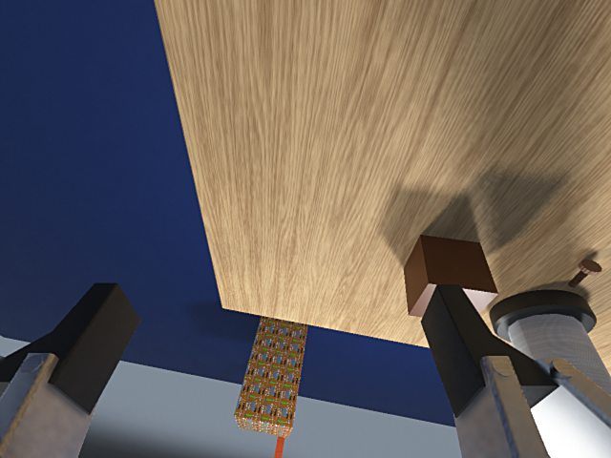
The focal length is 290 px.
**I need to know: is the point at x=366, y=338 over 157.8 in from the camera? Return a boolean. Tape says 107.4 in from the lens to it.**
false

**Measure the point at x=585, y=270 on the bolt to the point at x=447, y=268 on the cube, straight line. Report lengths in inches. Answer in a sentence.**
It comes to 5.4 in.

